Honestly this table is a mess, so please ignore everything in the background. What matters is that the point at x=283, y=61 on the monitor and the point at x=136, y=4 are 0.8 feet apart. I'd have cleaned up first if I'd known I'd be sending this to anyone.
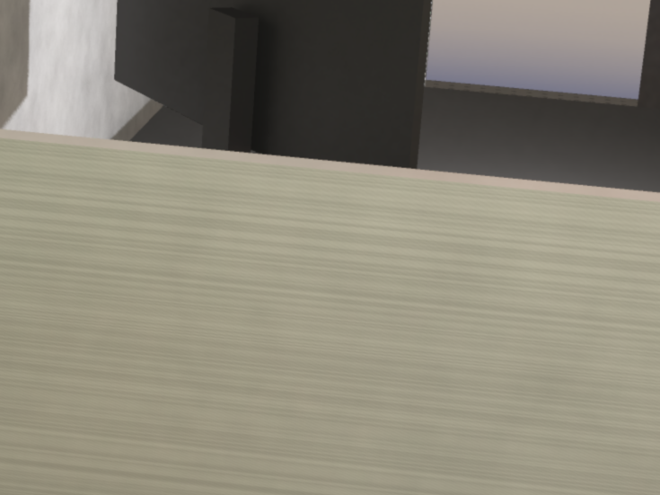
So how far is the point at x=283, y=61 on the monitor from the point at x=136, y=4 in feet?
0.8 feet
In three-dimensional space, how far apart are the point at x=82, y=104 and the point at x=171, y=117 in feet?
approx. 0.6 feet
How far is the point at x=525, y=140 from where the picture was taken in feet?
approx. 6.2 feet
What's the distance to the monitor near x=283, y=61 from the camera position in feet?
approx. 4.1 feet
